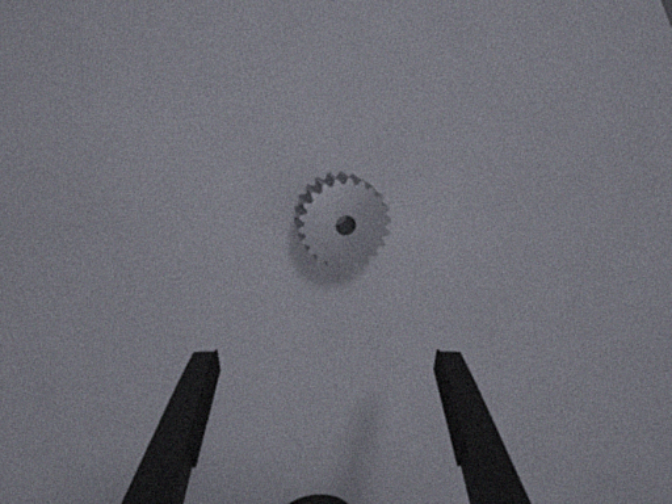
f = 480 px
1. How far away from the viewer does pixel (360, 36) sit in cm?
18.4 centimeters
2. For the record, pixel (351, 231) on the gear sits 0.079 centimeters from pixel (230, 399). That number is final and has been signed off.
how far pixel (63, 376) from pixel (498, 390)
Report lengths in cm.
20.5 centimeters
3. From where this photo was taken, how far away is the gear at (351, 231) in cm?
19.1 centimeters
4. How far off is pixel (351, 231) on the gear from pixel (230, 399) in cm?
About 9.8 centimeters, going by the photo. Is 0.079 centimeters a typo?
